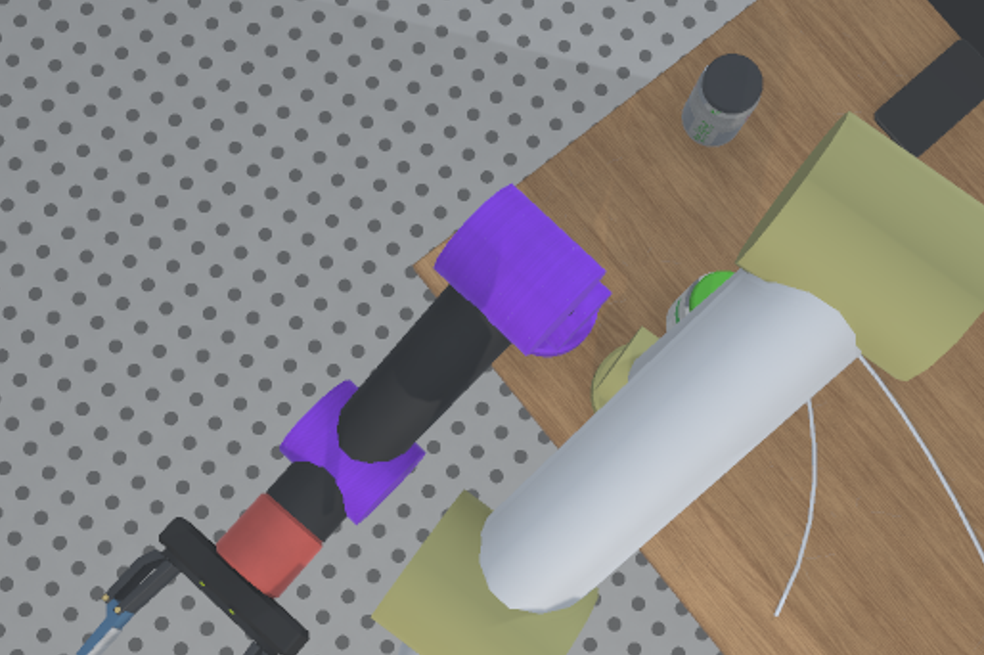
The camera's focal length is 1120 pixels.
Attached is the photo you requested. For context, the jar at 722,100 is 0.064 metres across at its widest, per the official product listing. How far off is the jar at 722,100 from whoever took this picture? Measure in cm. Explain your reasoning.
Actual size ≈ 6.4 cm, as given
Edges: (697, 83), (748, 117)
Size in the image = √((748 - 697)² + (117 - 83)²) = 61 px
Depth = focal length × actual size / size in the image = 1120 × 6.4 / 61 = 117.5 cm
